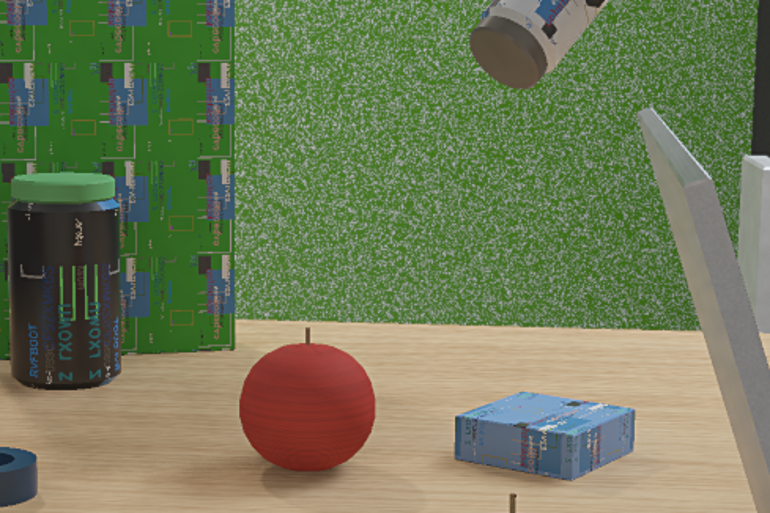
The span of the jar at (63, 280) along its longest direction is 15 cm.
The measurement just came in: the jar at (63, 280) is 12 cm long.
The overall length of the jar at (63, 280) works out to 12 cm.
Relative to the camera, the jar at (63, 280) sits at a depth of 91 cm.
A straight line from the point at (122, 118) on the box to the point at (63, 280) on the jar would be 13 cm long.
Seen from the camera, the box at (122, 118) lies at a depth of 100 cm.
